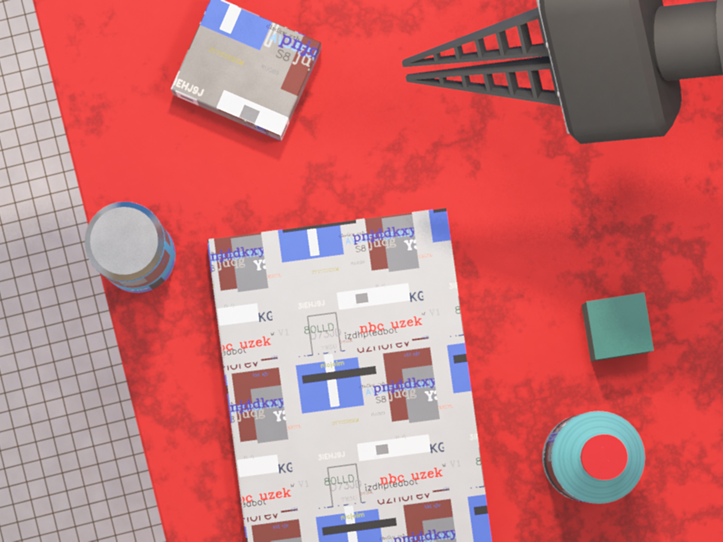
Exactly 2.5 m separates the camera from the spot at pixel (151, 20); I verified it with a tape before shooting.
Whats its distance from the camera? 2.5 m
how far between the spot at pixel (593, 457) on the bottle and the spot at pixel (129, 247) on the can 0.41 m
